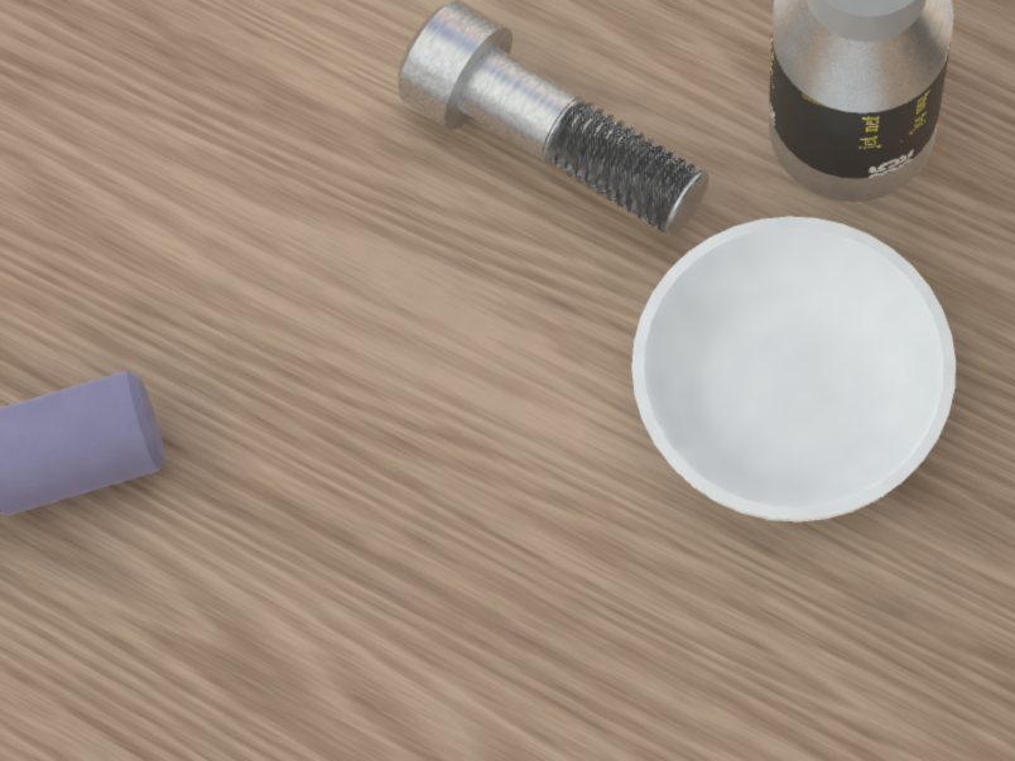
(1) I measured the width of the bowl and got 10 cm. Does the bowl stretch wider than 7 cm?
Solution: Yes.
